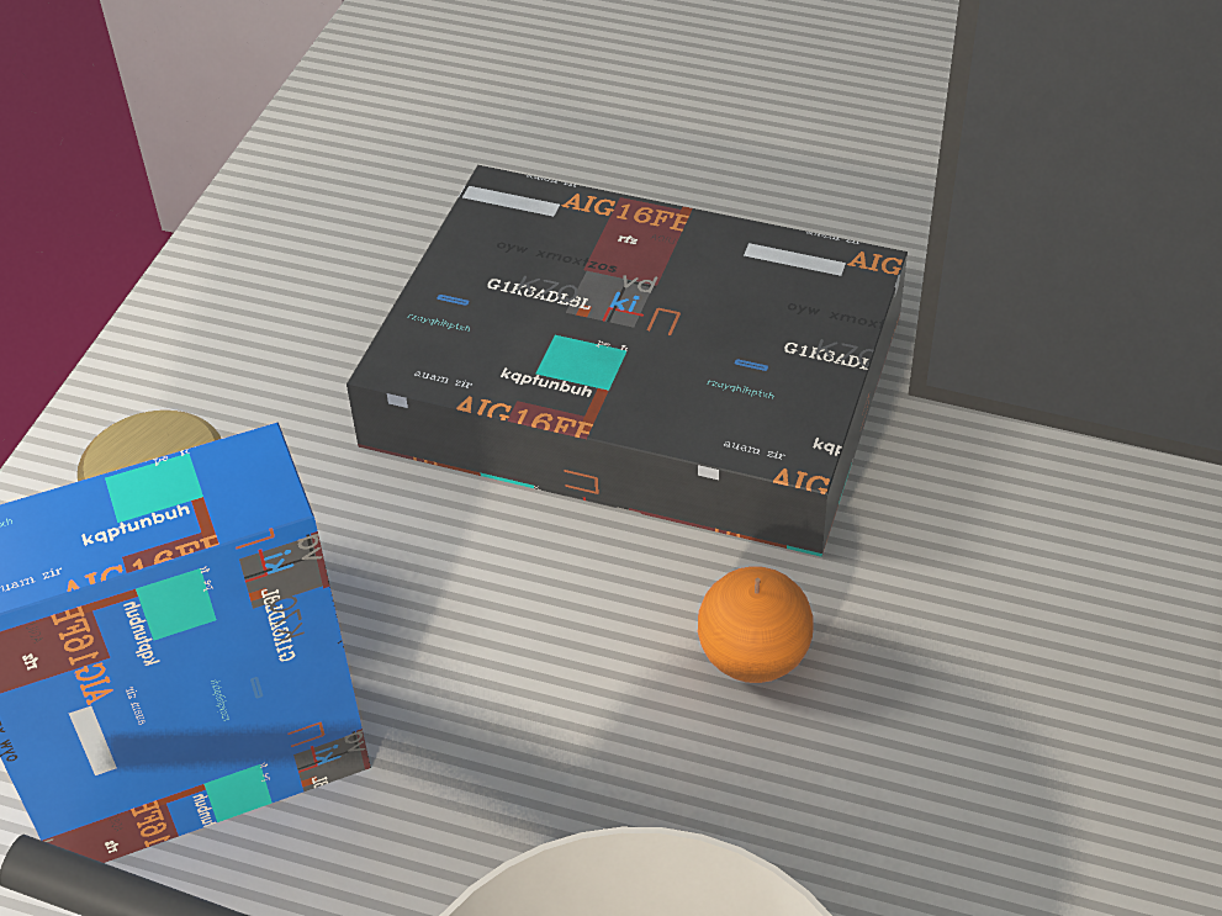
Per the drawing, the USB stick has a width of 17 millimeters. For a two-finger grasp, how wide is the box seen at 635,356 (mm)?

It's about 288 millimeters across.

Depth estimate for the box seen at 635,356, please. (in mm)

Somewhere near 1067 millimeters.

